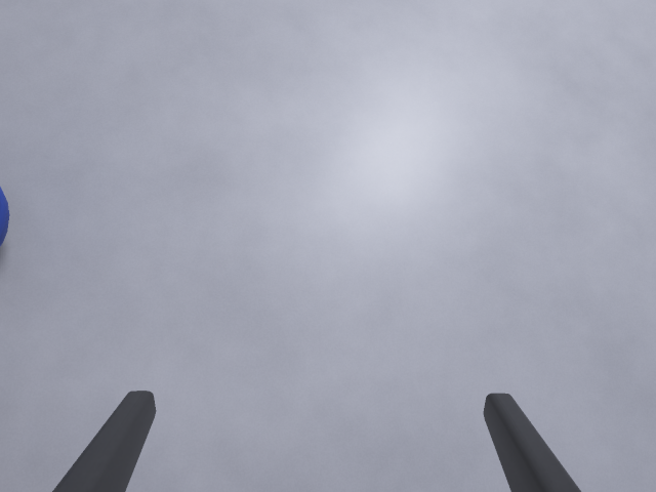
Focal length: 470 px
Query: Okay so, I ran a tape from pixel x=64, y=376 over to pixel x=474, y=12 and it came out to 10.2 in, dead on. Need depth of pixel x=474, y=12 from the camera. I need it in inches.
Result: 9.9 in.
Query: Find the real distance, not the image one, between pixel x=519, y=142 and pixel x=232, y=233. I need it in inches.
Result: 5.7 in.
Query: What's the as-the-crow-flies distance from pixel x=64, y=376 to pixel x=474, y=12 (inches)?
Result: 10.2 in.
